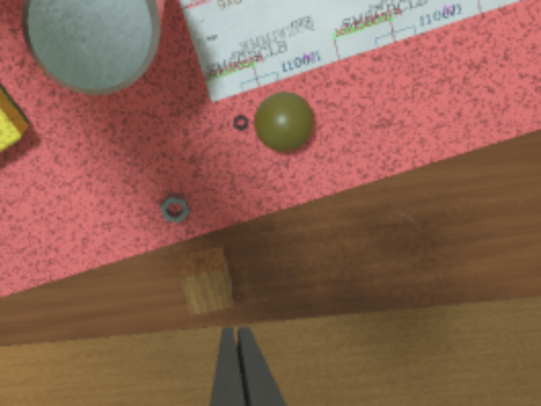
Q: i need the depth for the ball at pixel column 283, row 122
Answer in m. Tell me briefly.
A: Close to 0.419 m.
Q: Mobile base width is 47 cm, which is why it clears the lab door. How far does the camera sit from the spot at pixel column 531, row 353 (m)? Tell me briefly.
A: Close to 1.697 m.
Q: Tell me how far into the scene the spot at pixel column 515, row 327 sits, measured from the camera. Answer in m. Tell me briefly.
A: 1.654 m.
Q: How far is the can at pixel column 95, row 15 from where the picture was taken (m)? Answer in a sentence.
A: The can at pixel column 95, row 15 sits about 0.295 m away.
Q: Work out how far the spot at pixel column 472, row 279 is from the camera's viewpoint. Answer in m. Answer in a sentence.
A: The camera is 0.541 m from the spot at pixel column 472, row 279.
